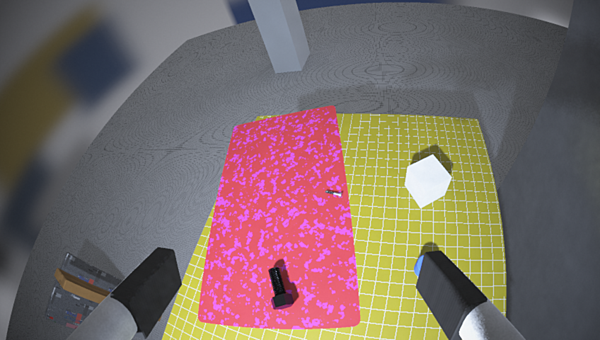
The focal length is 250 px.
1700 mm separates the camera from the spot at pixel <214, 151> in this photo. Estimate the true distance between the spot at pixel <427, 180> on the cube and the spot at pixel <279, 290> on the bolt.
approximately 240 mm
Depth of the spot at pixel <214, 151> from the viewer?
1700 mm
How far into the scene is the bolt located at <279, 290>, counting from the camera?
approximately 291 mm
